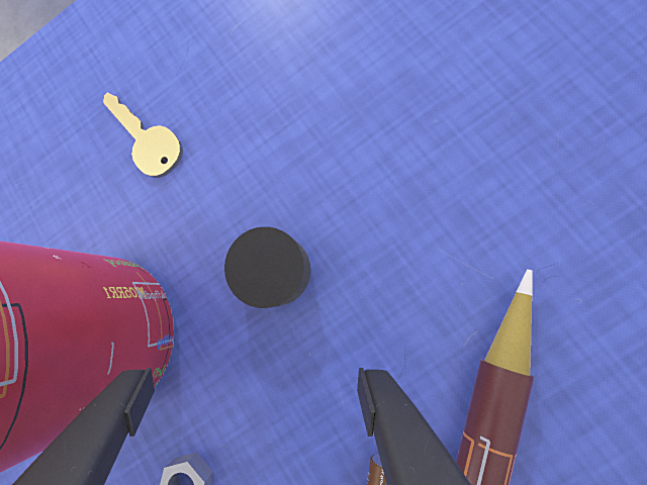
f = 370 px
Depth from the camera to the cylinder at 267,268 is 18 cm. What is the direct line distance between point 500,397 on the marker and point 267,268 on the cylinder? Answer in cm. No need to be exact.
12 cm
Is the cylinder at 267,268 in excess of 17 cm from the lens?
yes
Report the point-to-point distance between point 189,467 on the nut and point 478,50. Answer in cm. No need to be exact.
27 cm
